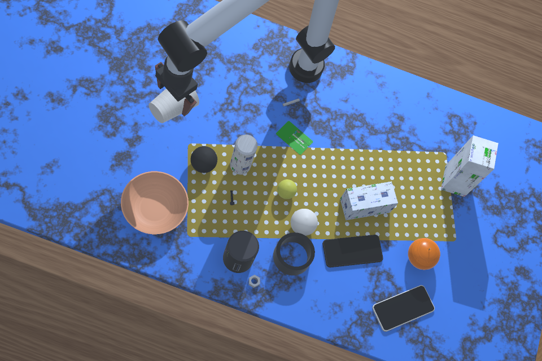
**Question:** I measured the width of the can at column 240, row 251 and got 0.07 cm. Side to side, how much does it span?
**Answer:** That 0.07 cm doesn't fit this picture. I'd estimate 0.07 m.

